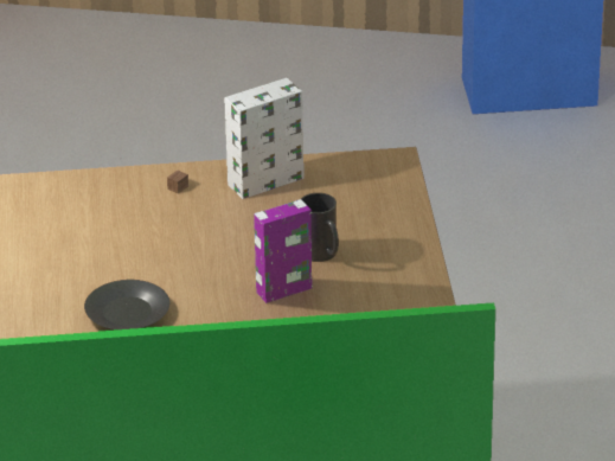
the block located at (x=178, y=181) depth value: 5.5 m
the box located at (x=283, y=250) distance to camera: 5.1 m
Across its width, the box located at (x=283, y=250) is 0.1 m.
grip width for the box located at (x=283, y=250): 0.1 m
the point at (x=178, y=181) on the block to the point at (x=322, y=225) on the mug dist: 0.4 m
